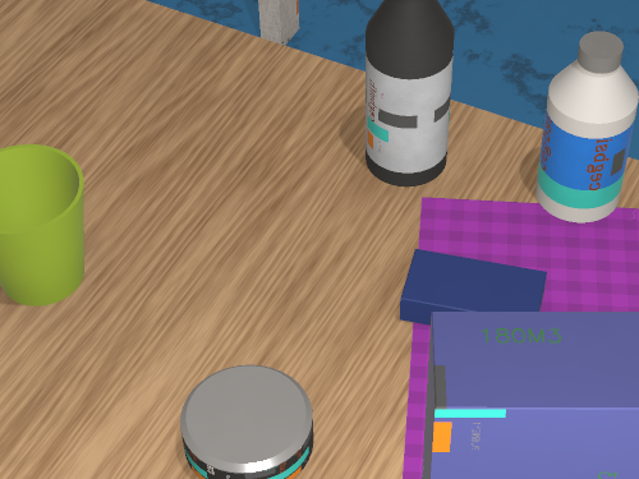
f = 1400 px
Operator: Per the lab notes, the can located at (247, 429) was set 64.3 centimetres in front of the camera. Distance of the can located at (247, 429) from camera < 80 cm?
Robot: Yes
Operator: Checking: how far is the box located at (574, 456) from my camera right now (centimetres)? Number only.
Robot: 51.5
